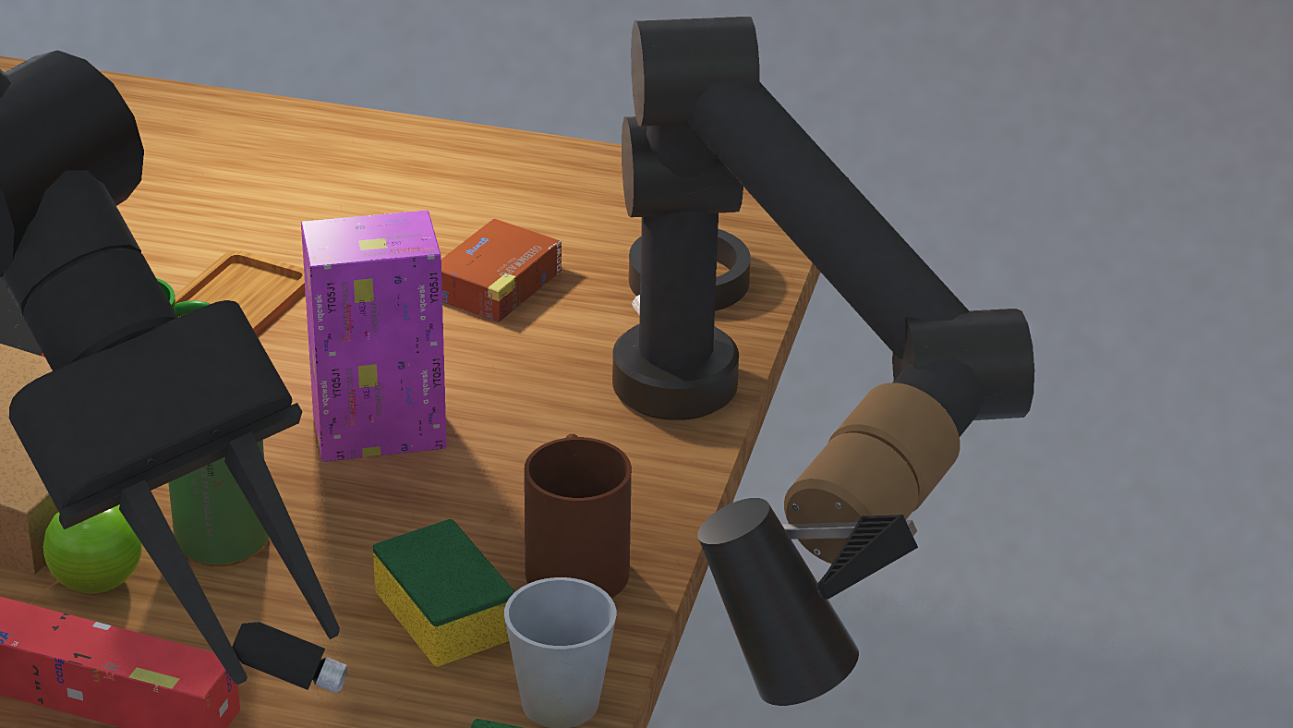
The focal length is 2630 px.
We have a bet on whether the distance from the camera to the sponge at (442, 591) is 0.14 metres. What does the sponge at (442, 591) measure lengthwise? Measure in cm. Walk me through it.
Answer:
Distance ≈ 175.2 cm
Opposite edges: (400, 535), (490, 648)
Size in the image = sqrt((490 - 400)^2 + (648 - 535)^2) = 144 px
True size = distance * size in the image / focal length = 175.2 * 144 / 2630 = 9.6 cm
